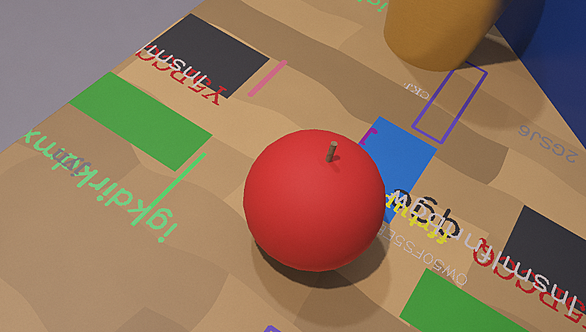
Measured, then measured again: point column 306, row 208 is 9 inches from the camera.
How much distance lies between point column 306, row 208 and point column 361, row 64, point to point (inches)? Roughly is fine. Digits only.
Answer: 6
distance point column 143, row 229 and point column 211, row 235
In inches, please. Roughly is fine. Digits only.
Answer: 1
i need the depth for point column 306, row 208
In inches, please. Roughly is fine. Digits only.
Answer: 9
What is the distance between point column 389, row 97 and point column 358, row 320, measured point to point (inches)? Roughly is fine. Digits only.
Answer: 5
